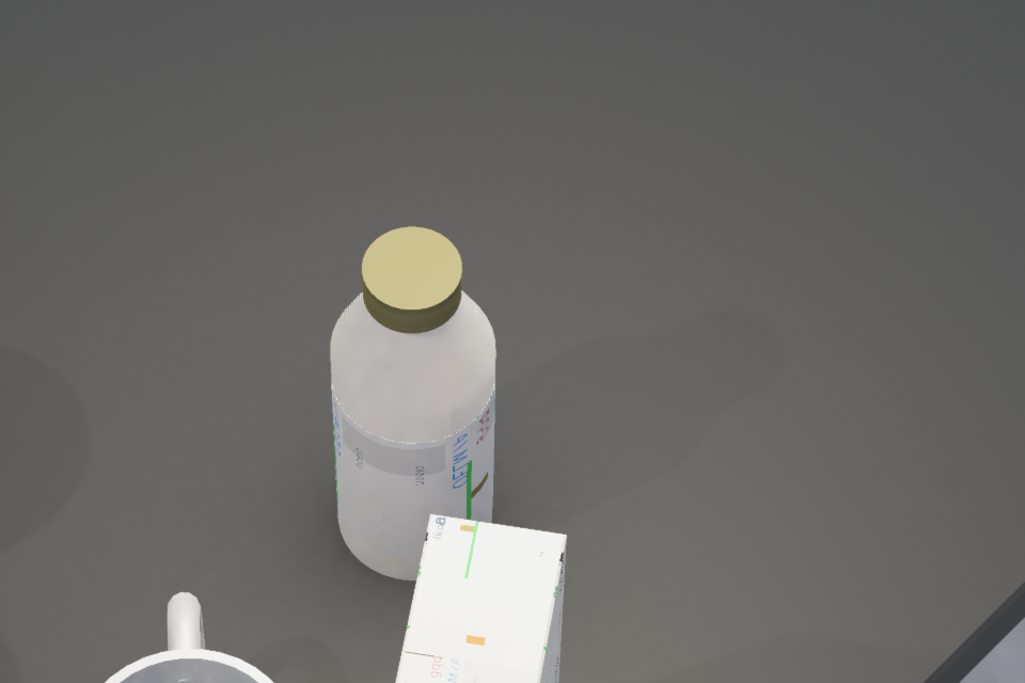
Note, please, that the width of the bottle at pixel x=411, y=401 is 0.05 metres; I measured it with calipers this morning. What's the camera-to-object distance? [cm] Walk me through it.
Real size = 5.0 cm, as given
Opposite edges: (332, 403), (494, 403)
Size in the image = 494 - 332 = 162 px
Focal length ≈ 3710 px
Depth = focal length × real size / size in the image = 3710 × 5.0 / 162 = 114.5 cm
